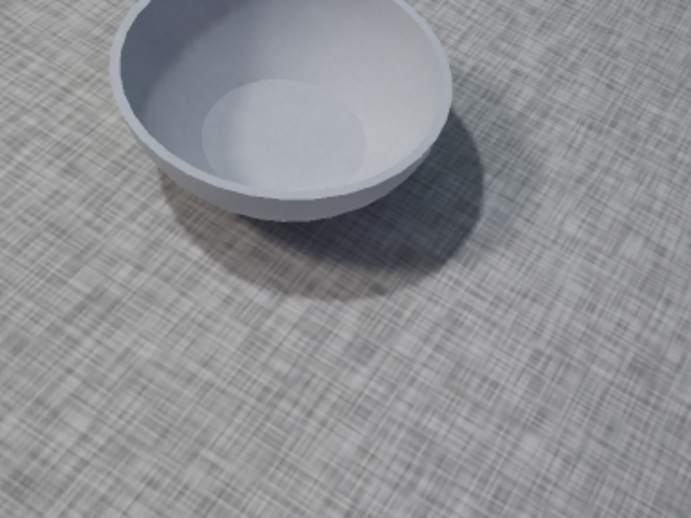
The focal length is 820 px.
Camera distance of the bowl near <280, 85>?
Looks like 30.9 cm.
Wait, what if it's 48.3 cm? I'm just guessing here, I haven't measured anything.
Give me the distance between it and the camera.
Around 30.9 cm.
